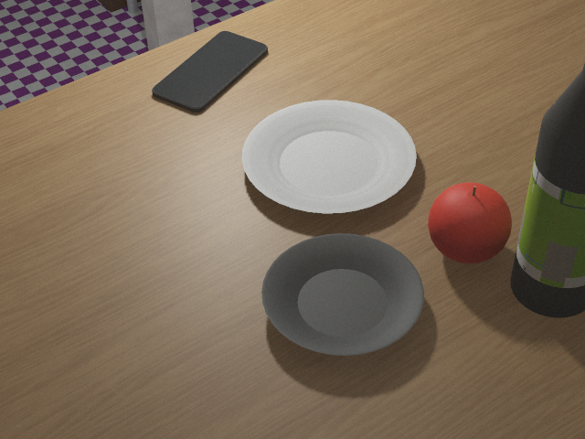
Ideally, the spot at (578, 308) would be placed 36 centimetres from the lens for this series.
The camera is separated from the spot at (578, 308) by 86.5 centimetres.
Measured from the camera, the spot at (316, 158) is 102.7 centimetres away.
